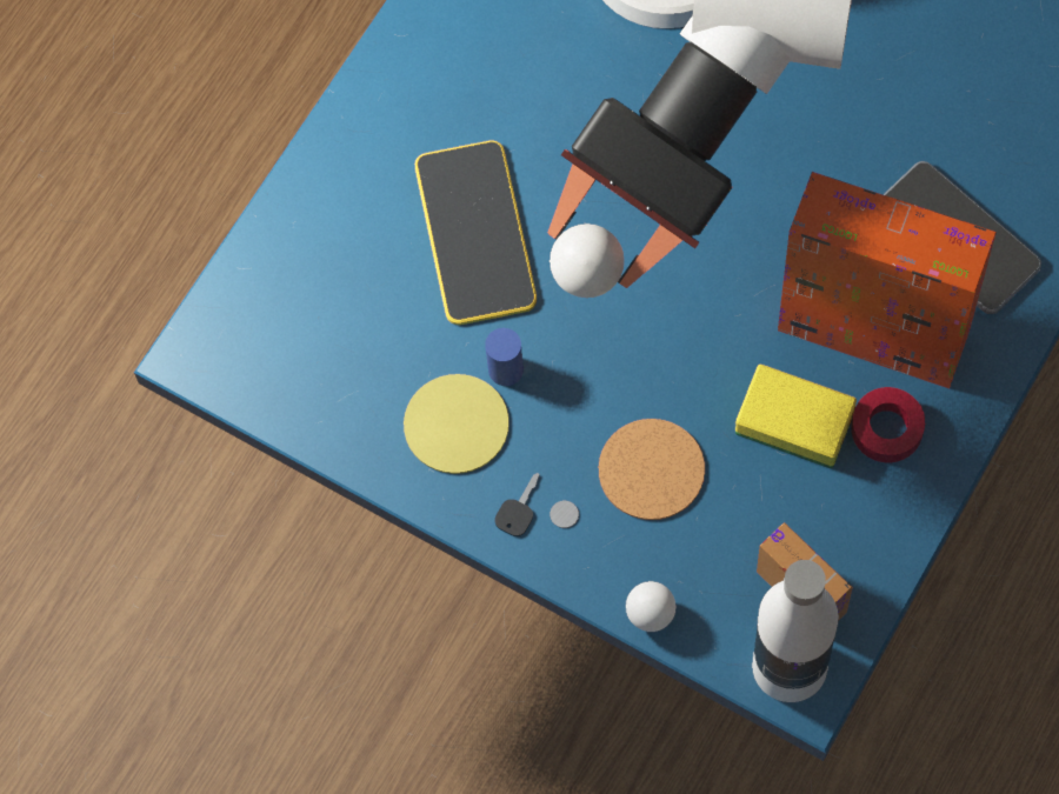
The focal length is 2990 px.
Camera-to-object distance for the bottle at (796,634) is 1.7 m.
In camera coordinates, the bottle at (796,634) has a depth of 1.7 m.
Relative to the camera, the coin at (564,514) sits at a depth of 1.9 m.
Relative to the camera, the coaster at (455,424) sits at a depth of 1.9 m.
